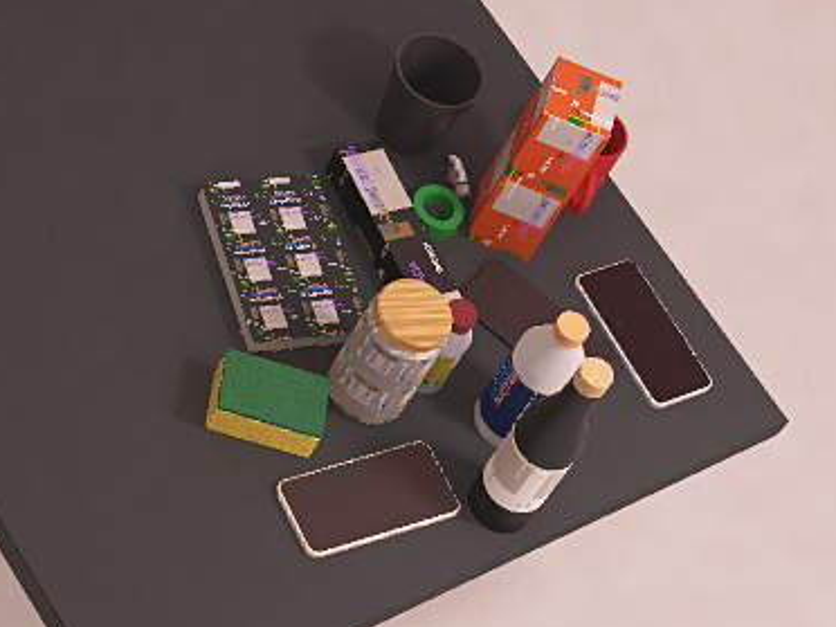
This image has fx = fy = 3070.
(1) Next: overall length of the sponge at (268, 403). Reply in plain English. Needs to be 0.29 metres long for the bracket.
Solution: The span of the sponge at (268, 403) along its longest direction is 0.1 metres.
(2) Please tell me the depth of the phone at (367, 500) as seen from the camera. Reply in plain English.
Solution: The z-distance from the camera to the phone at (367, 500) is 2.72 metres.
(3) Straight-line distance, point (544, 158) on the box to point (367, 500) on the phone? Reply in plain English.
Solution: A string stretched from point (544, 158) on the box to point (367, 500) on the phone would measure 0.36 metres.
